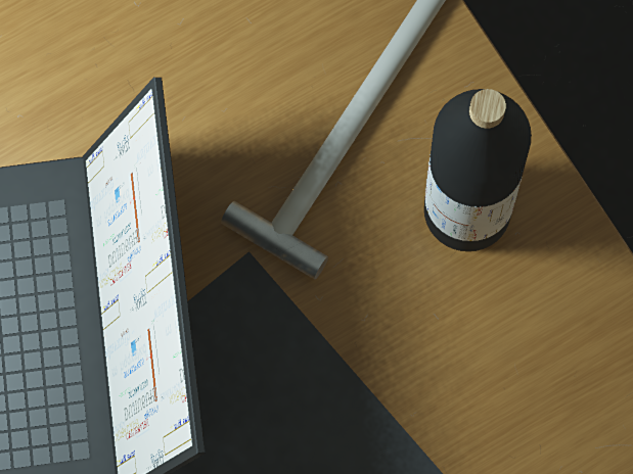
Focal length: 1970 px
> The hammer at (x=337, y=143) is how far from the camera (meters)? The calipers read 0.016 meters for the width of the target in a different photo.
1.97 meters
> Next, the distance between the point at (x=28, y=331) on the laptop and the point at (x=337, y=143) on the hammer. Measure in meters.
0.36 meters
